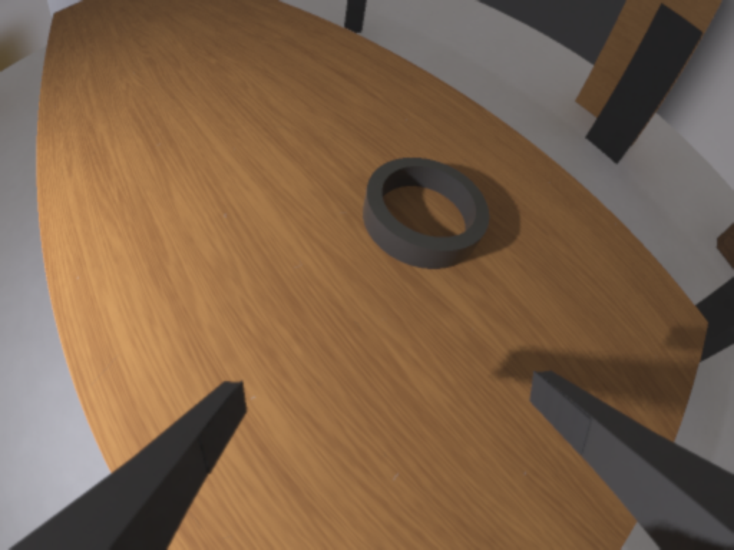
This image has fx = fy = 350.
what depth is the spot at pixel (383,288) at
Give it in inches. 9.7 inches
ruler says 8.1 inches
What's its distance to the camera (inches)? 8.1 inches
